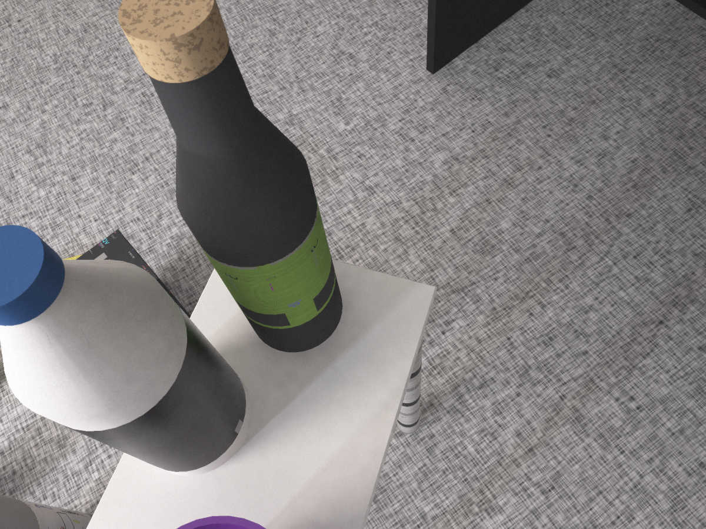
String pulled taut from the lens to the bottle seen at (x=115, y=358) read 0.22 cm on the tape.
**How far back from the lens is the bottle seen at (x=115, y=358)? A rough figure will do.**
Roughly 0.22 m. The 0.22 cm figure must have the wrong number or unit.

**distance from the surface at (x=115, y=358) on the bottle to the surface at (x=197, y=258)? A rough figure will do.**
About 0.55 m.

